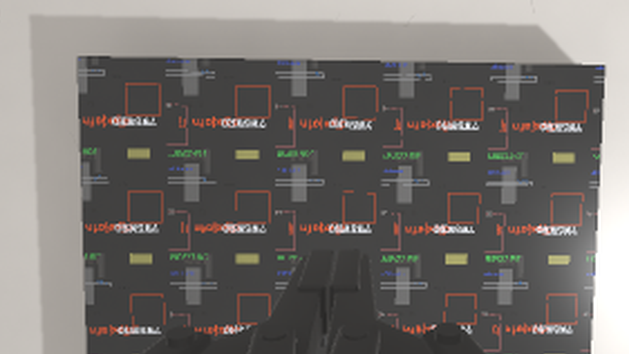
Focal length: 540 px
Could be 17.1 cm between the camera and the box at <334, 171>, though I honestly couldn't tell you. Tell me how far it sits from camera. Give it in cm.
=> approx. 26.7 cm
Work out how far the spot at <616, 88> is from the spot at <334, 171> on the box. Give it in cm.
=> approx. 16.6 cm
